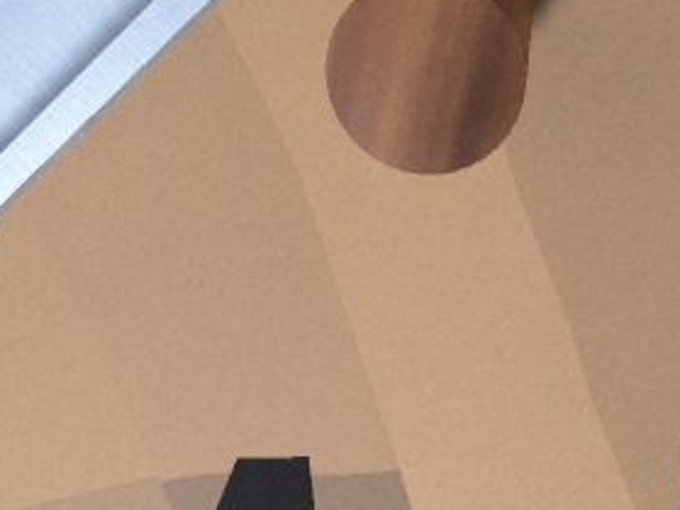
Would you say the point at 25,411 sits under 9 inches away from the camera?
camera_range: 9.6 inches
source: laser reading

no

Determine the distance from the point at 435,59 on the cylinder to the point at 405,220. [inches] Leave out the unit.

3.1

